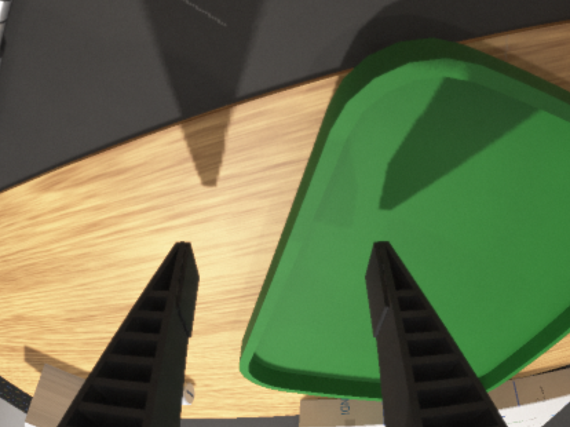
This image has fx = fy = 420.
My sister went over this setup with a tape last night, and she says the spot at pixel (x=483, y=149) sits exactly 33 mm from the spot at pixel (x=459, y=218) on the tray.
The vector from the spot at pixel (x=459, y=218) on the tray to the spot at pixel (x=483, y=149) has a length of 33 mm.
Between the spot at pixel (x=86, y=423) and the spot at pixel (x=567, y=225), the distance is 193 mm.
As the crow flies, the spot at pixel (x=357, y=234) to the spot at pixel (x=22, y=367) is 341 mm.
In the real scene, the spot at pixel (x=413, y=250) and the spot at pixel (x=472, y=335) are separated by 93 mm, point to point.
